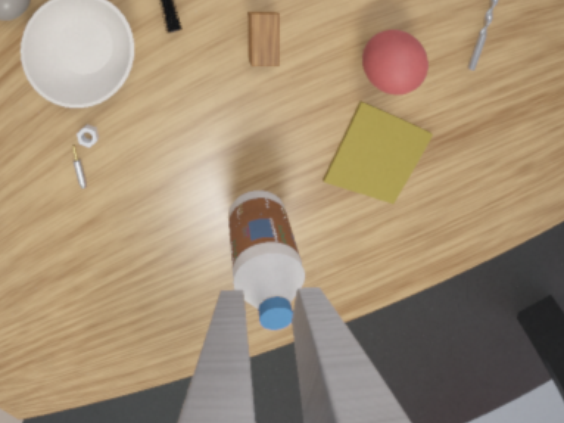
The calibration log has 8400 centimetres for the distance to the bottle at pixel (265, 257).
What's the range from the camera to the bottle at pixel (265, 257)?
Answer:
Roughly 33.6 centimetres. The 8400 centimetres figure must have the wrong number or unit.
